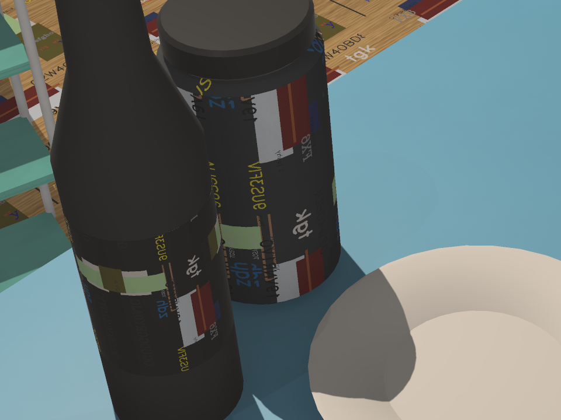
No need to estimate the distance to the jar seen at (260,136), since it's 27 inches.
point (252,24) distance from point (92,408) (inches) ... 9
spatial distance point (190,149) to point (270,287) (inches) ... 7
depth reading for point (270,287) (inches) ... 30
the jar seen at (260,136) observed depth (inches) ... 27
